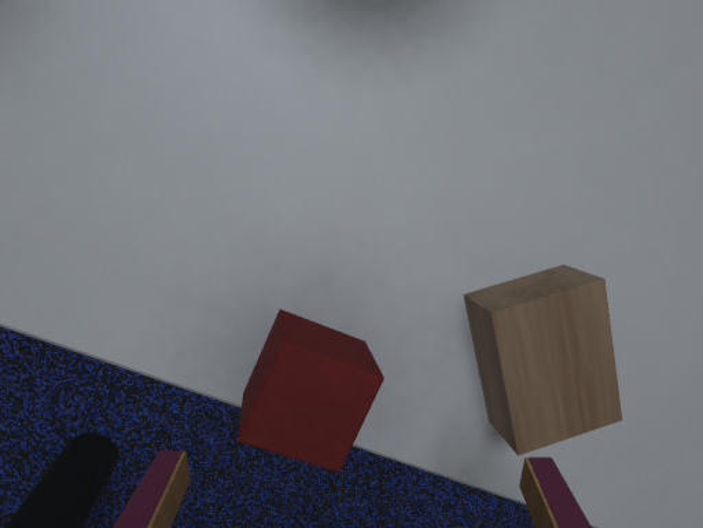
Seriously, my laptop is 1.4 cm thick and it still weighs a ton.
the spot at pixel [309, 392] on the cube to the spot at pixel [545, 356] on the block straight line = 8.3 cm
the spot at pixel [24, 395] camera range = 78 cm
